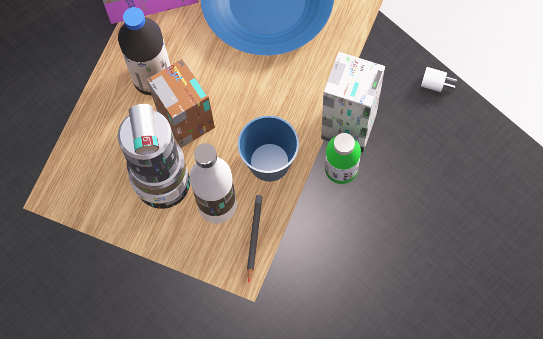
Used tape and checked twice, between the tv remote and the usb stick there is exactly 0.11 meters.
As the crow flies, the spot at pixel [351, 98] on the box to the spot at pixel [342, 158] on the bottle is 0.11 meters.
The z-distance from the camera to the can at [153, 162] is 1.46 meters.
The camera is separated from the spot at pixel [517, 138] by 1.67 meters.
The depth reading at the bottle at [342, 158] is 1.57 meters.
